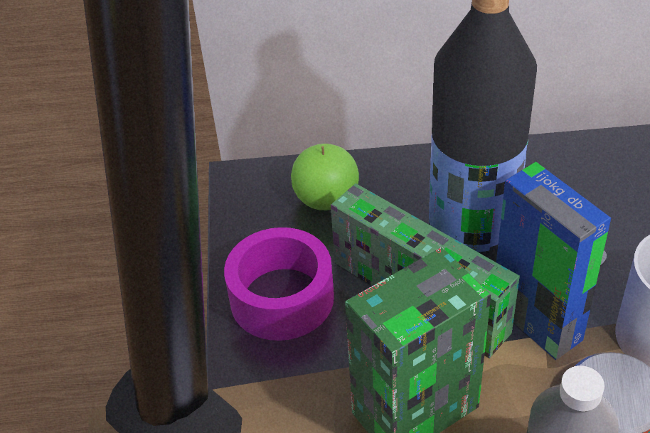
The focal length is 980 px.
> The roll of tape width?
around 9.8 centimeters
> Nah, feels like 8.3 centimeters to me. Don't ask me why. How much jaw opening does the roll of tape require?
around 9.8 centimeters
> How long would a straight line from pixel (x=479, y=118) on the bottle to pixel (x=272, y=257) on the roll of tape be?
around 27.2 centimeters
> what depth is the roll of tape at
around 97.8 centimeters
